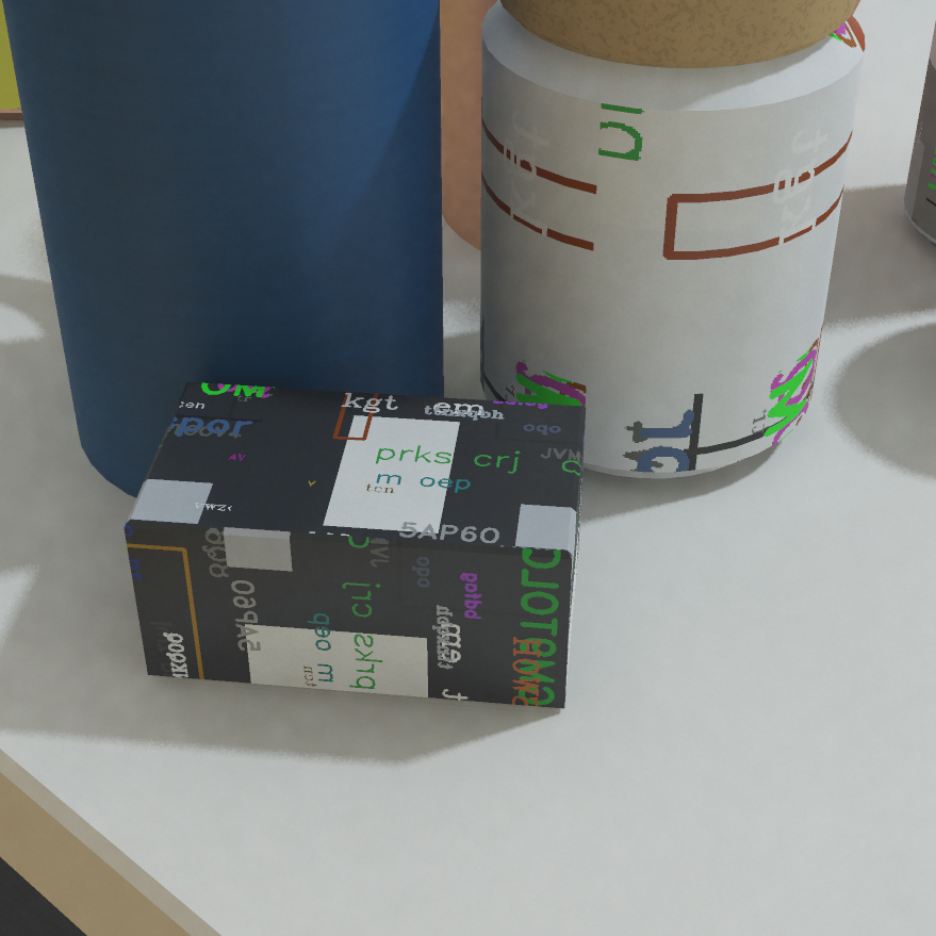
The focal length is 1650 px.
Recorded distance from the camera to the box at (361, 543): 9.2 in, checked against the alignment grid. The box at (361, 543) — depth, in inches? 9.2 in
